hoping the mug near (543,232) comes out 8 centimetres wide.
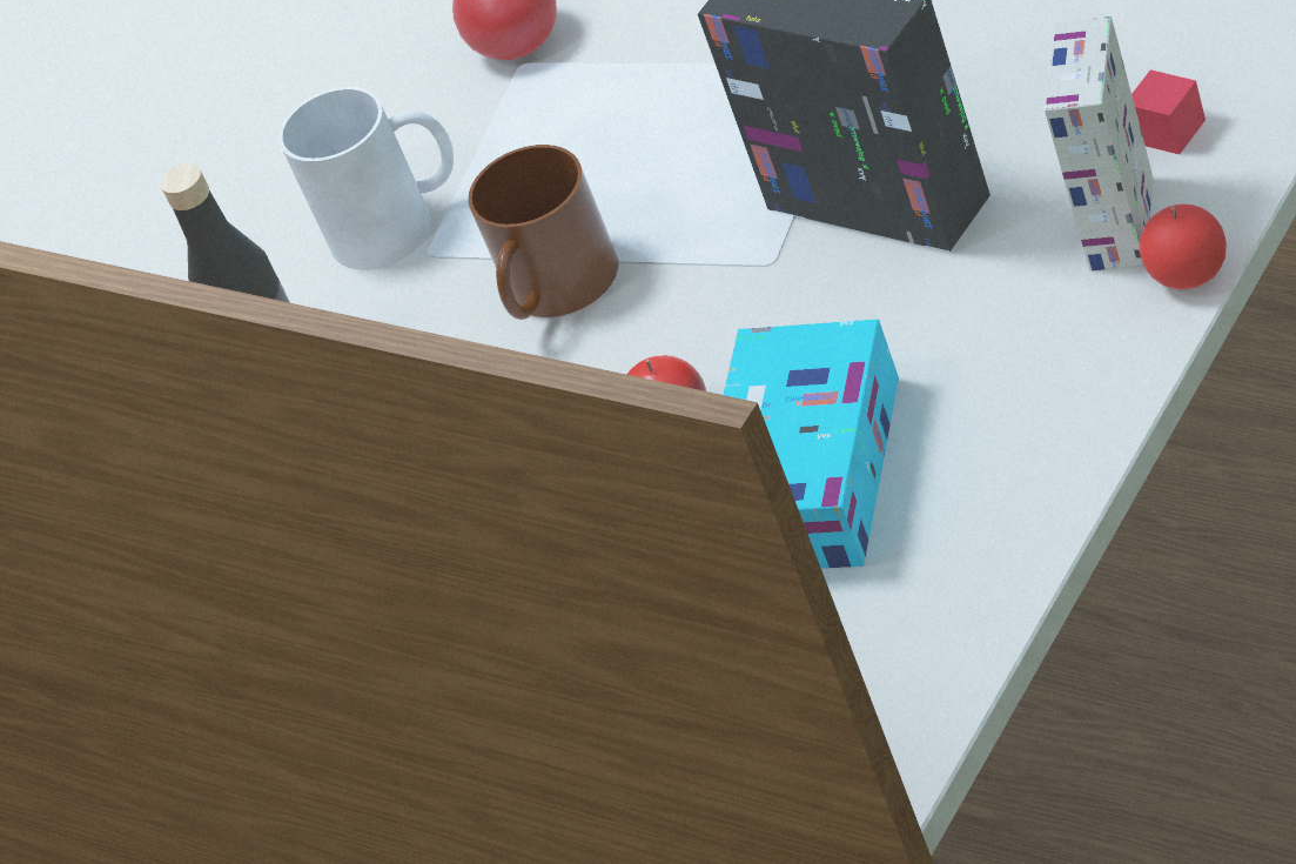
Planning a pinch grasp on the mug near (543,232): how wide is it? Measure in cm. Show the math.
Depth ≈ 270.9 cm
Opposite edges: (487, 249), (600, 211)
Span in the image = √((600 − 487)² + (249 − 211)²) = 119 px
Focal length ≈ 3720 px
Actual span = depth × span in the image ÷ focal length = 270.9 × 119 ÷ 3720 = 8.7 cm
